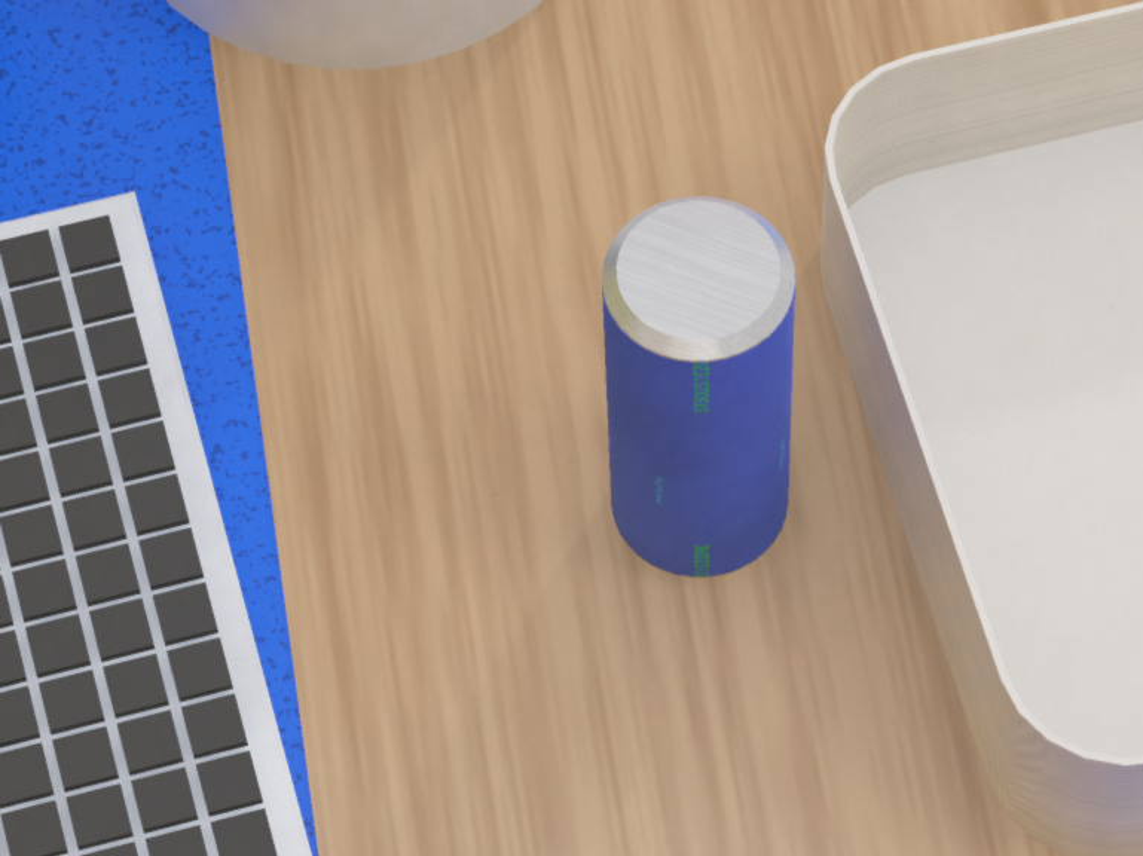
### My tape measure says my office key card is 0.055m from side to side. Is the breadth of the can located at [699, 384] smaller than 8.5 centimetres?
Yes

